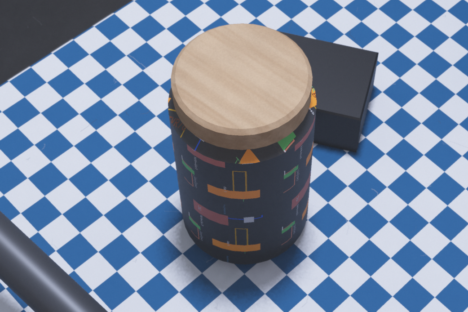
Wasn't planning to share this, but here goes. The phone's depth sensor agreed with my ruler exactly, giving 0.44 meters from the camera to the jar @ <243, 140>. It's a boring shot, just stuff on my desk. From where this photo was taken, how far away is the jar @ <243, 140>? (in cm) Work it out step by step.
Distance = 44.0 cm (as stated)
There's nothing to calculate: the depth is 44.0 cm.
